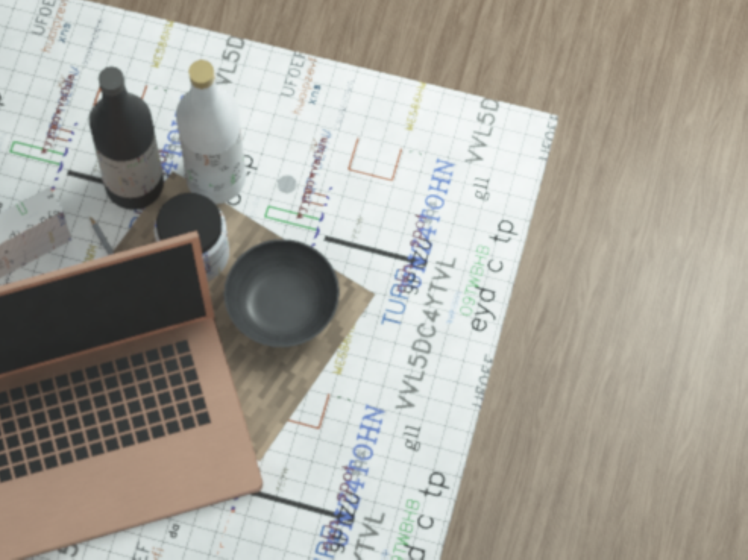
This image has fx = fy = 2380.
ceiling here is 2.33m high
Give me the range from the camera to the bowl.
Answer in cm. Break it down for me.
Physical span ≈ 13.9 cm
Endpoints: (225, 292), (339, 292)
Span in pixels = 339 - 225 = 114 px
Depth = focal length * physical span / span in pixels = 2380 * 13.9 / 114 = 290.2 cm
